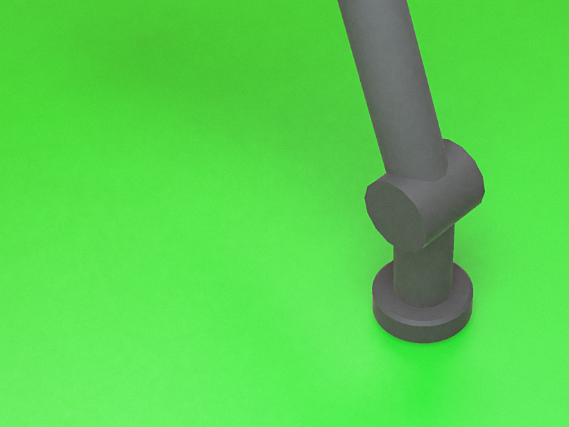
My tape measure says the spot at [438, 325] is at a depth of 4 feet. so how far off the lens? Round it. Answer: 4 feet
